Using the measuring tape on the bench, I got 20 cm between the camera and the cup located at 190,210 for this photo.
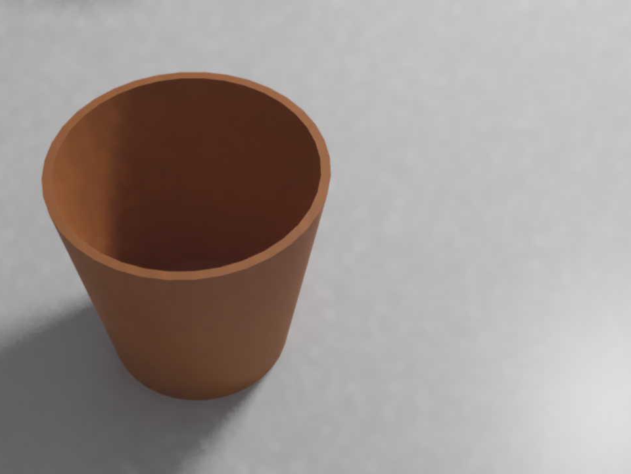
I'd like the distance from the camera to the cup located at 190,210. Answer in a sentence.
It's 20 cm, as stated.
